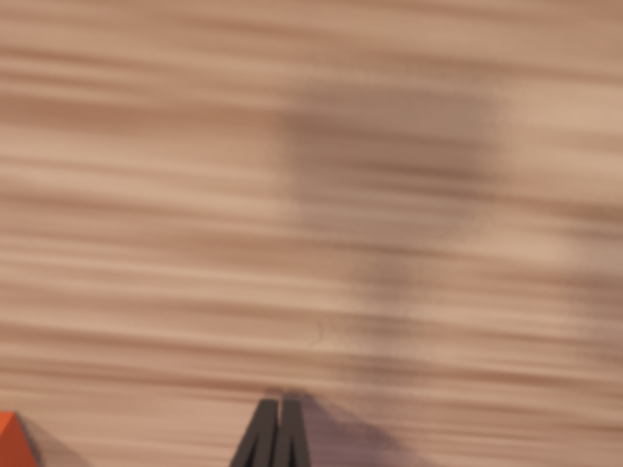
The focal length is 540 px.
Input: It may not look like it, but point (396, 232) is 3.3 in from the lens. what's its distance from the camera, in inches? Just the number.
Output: 3.3
